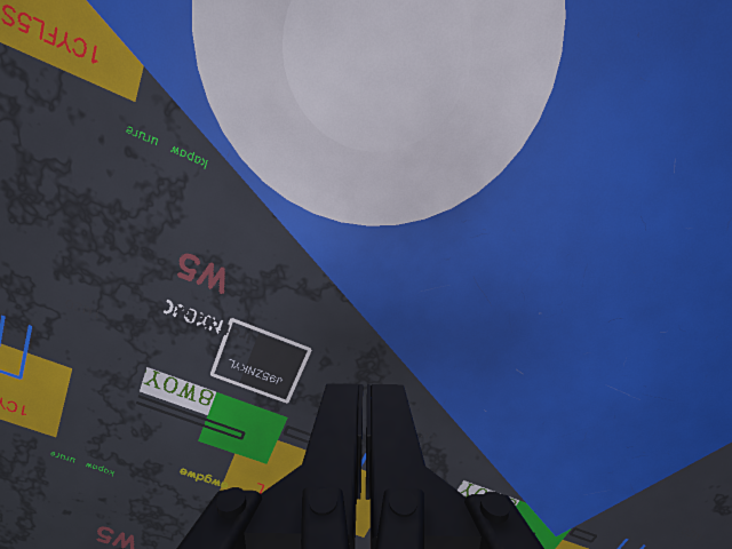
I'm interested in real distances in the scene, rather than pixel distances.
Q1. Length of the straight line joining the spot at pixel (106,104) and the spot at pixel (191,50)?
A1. 5 centimeters.

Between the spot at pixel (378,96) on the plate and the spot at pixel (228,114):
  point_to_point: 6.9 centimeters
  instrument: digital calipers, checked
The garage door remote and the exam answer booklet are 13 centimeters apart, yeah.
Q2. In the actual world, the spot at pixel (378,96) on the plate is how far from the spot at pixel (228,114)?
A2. 6.9 centimeters.

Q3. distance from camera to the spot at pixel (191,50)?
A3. 17.7 centimeters.

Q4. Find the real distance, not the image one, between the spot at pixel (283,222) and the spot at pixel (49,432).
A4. 20.7 centimeters.

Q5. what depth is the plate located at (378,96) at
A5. 17.9 centimeters.

